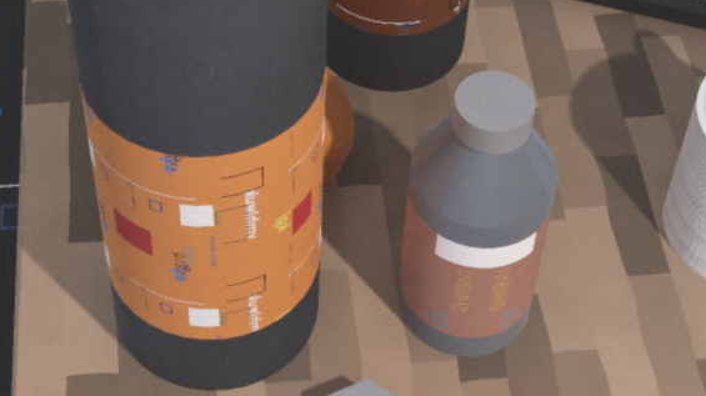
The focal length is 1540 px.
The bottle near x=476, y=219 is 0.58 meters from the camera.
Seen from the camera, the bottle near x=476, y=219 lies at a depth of 0.58 meters.
